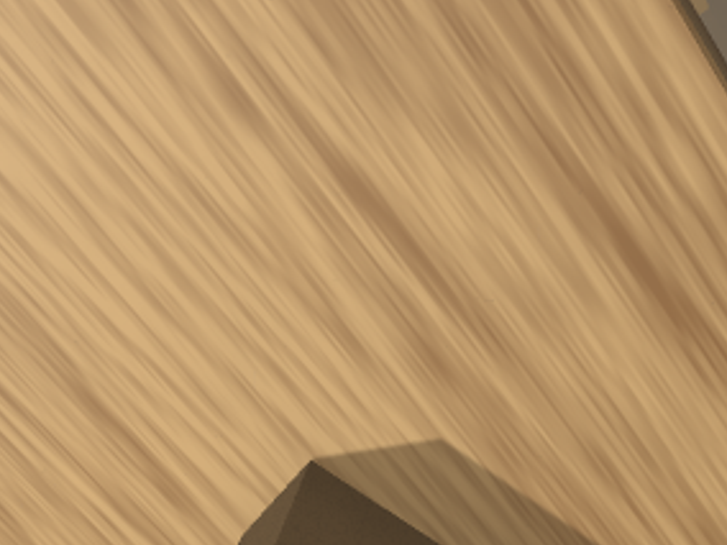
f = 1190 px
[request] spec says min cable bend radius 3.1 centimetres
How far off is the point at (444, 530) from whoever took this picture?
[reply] 57.9 centimetres.
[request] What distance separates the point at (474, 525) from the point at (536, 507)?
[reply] 3.3 centimetres.
